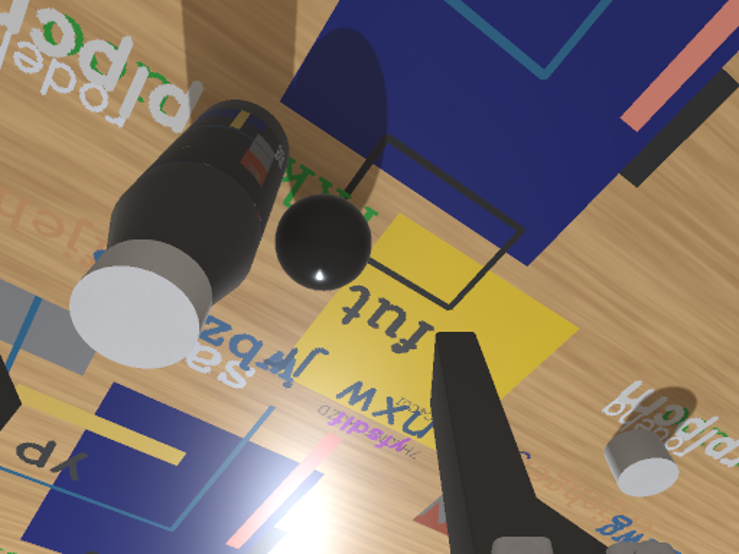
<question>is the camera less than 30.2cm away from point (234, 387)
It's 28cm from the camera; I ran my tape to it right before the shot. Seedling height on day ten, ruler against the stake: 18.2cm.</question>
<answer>yes</answer>
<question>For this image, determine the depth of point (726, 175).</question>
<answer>22.1cm</answer>
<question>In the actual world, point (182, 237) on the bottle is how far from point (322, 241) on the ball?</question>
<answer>7.6cm</answer>
